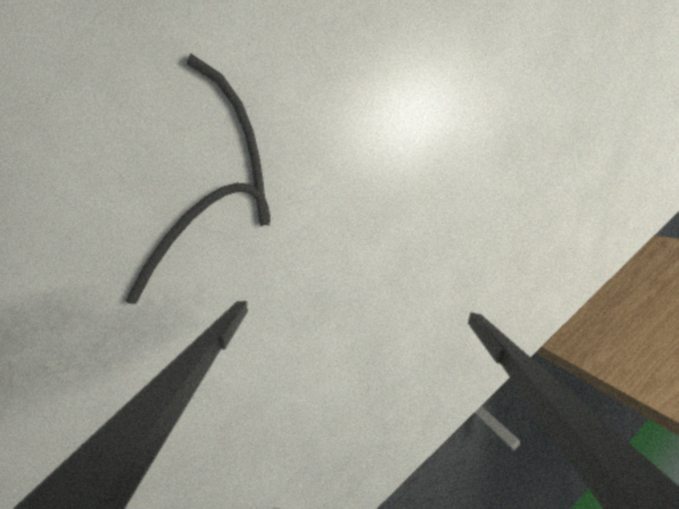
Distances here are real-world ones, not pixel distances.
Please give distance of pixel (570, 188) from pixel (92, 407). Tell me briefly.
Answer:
Around 54.8 centimetres.
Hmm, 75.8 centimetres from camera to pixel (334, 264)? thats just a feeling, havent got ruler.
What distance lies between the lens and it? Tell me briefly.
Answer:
I'd say 25.8 centimetres.
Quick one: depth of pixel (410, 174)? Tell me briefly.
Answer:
Around 26.3 centimetres.
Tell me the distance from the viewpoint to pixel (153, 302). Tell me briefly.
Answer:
It's roughly 20.6 centimetres from the lens.
